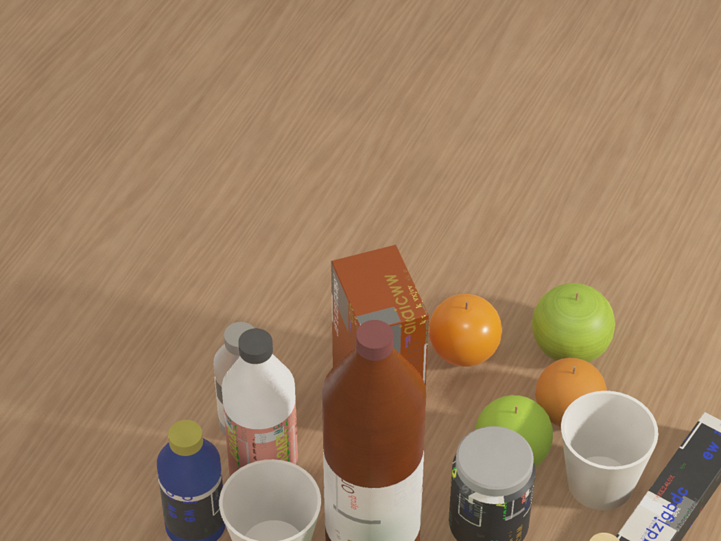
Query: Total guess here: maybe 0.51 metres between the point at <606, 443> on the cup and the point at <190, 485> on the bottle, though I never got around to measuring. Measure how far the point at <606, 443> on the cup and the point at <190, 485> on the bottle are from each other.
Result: 0.41 metres.
